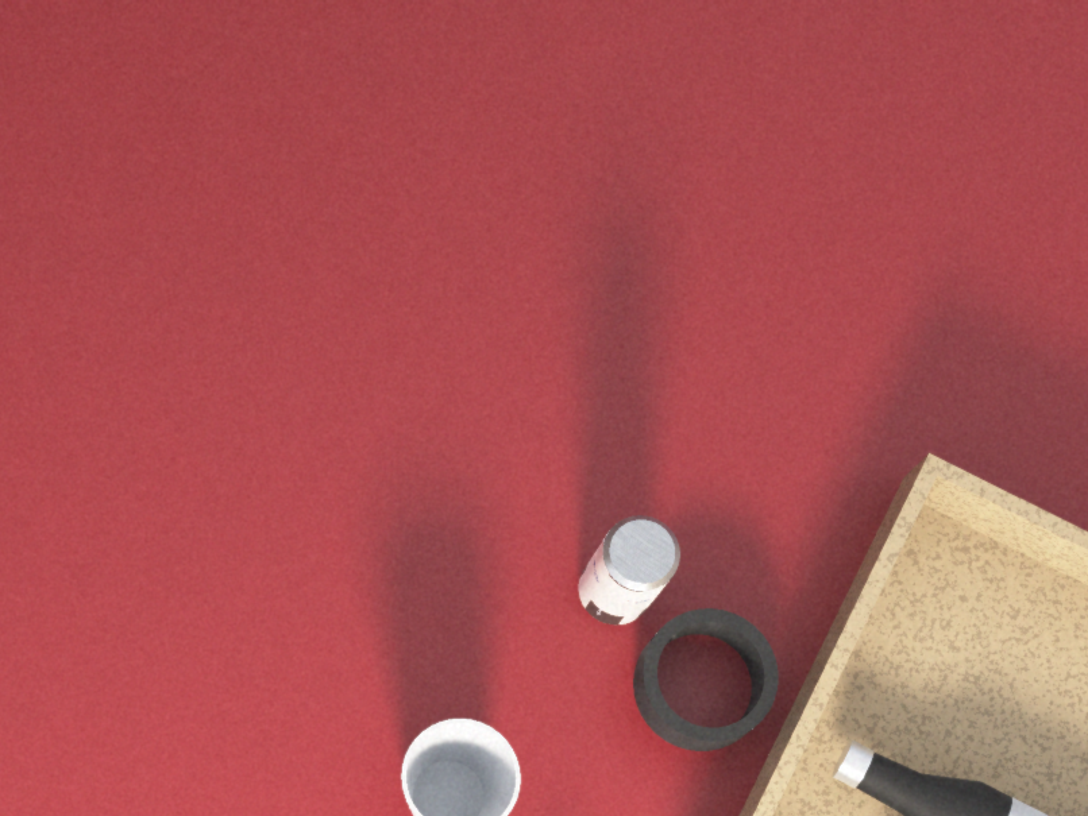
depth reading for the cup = 209 centimeters.
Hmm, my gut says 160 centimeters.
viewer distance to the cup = 209 centimeters.
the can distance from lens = 199 centimeters.
